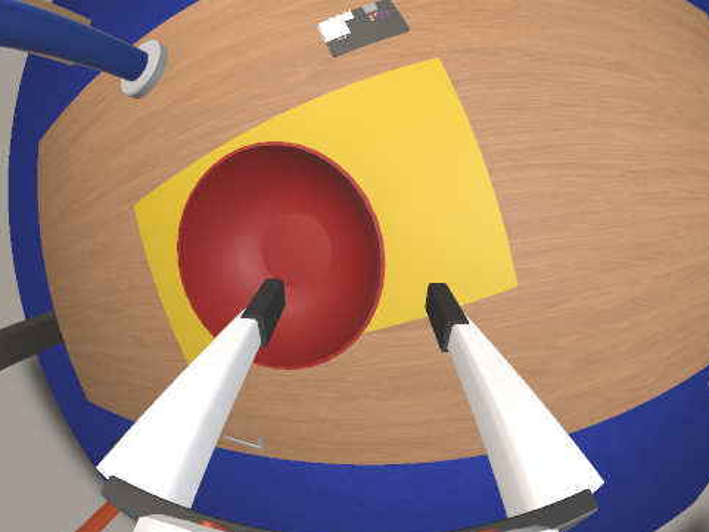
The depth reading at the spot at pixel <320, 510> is 136.5cm.
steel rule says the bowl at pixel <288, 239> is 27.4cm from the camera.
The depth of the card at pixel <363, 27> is 22.4cm.
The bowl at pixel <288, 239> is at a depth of 27.4cm.
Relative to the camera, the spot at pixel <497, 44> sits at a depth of 20.6cm.
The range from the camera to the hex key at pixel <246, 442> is 34.2cm.
